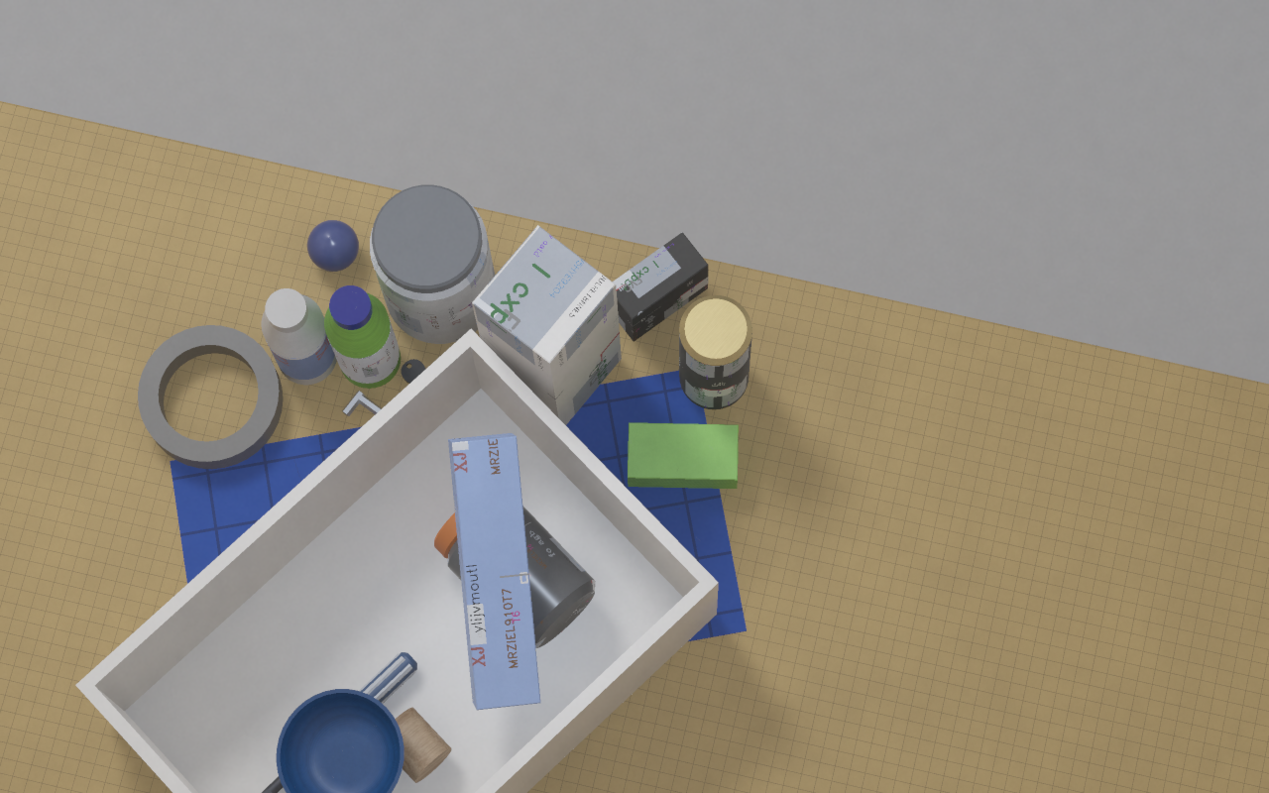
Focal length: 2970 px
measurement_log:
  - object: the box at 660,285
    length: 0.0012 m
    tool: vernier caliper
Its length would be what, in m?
0.0012 m can't be right. It looks like about 0.08 m.
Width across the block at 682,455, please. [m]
0.05 m
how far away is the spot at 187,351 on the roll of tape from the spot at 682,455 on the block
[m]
0.39 m
